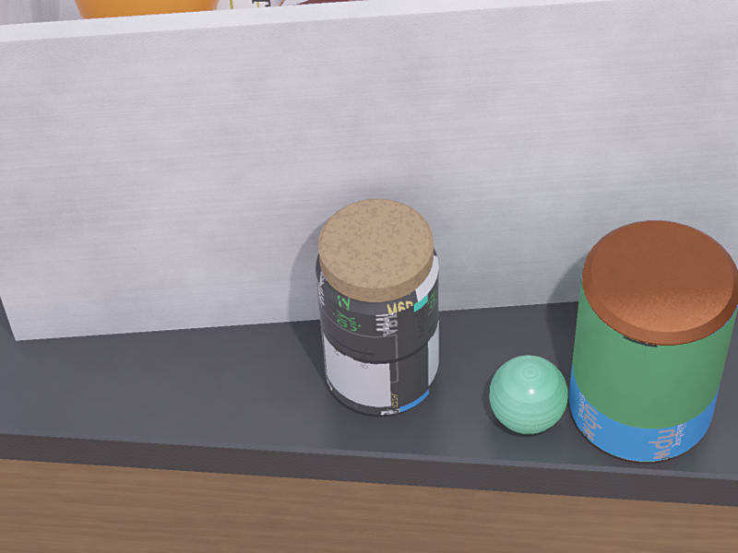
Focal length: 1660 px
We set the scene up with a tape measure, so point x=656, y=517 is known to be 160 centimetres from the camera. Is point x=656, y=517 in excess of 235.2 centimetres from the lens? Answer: nope
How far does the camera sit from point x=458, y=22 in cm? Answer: 62.2
